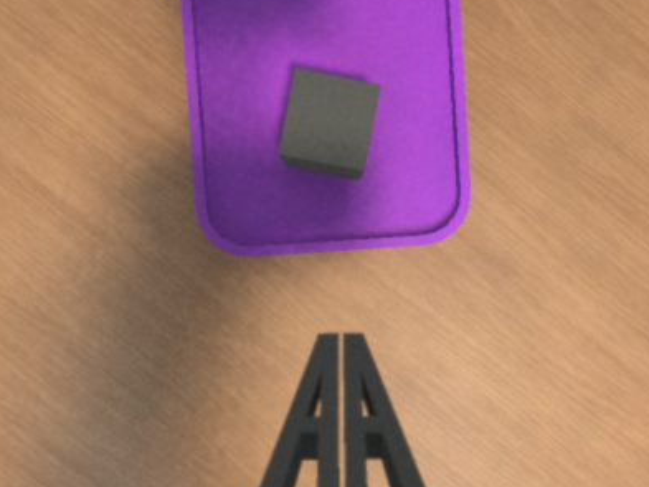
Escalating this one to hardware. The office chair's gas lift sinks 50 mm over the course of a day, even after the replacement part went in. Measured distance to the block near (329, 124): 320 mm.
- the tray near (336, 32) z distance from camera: 378 mm.
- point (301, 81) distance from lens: 320 mm.
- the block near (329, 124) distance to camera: 320 mm.
